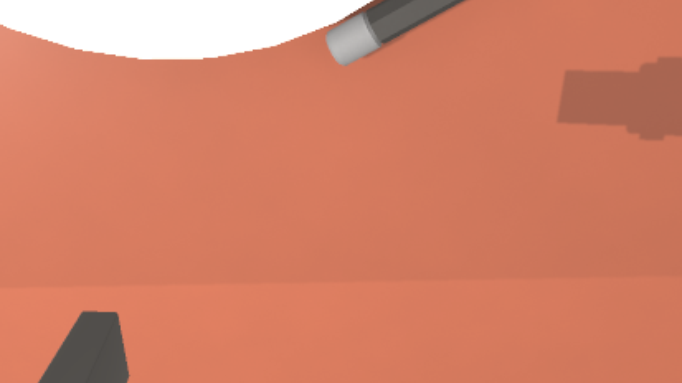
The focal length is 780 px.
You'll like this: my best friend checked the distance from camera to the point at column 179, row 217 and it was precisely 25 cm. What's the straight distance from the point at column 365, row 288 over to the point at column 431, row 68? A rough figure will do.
8 cm

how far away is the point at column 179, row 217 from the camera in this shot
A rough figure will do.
25 cm

